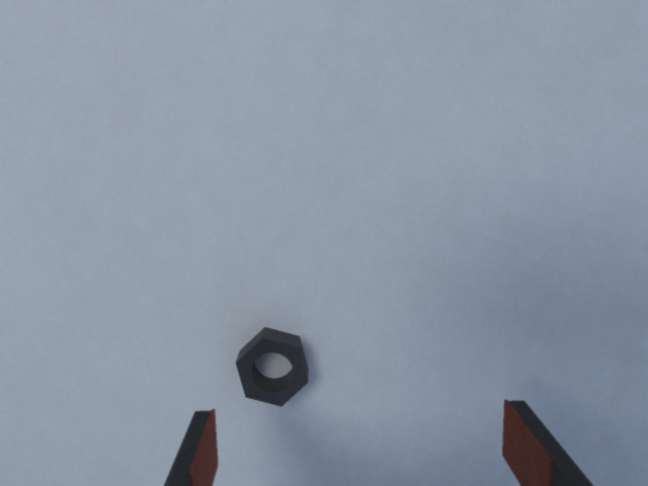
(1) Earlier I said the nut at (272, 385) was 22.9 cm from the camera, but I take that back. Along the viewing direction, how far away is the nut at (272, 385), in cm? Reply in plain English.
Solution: The distance between the lens and the nut at (272, 385) is 17.6 cm.
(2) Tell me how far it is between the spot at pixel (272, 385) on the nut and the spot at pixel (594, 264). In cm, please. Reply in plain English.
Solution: In the real scene, the spot at pixel (272, 385) on the nut and the spot at pixel (594, 264) are separated by 10.5 cm, point to point.
